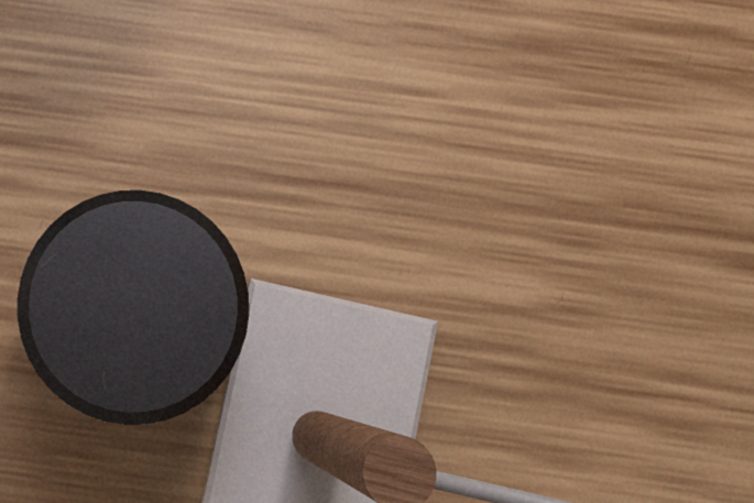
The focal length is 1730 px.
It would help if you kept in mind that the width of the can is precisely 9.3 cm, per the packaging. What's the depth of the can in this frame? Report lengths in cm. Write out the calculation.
Actual span = 9.3 cm, as given
Endpoints: (18, 307), (249, 307)
Apparent span = 249 - 18 = 231 px
Distance from the camera = focal length × actual span / apparent span = 1730 × 9.3 / 231 = 69.6 cm
